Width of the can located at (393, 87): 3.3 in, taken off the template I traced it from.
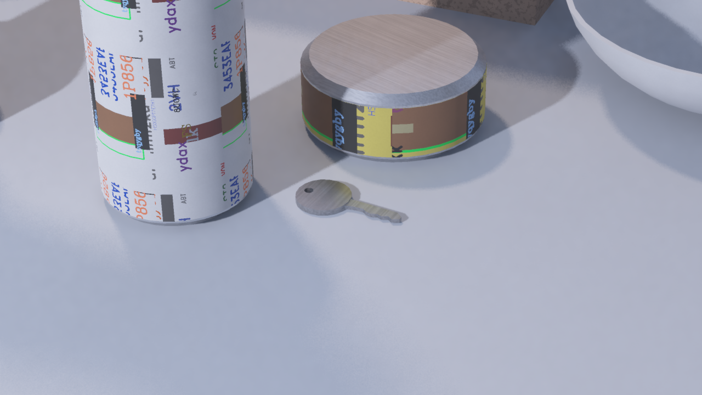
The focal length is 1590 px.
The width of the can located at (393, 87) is 3.3 in.
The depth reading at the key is 27.1 in.
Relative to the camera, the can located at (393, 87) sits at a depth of 27.8 in.
